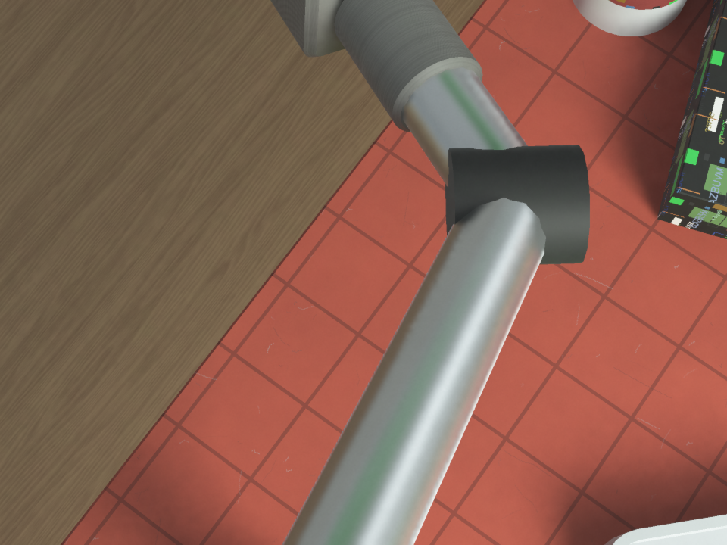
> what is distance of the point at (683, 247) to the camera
roughly 851 millimetres
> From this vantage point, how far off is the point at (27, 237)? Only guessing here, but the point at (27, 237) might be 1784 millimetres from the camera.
roughly 1660 millimetres
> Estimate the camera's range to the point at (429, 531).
roughly 797 millimetres
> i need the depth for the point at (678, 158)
roughly 837 millimetres
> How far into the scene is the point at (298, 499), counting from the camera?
roughly 803 millimetres
